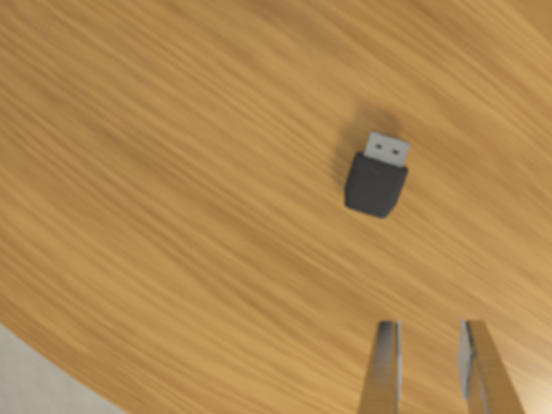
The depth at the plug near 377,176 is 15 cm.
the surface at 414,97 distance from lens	14.5 cm.
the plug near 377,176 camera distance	15 cm.
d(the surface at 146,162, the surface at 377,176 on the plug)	8.3 cm.
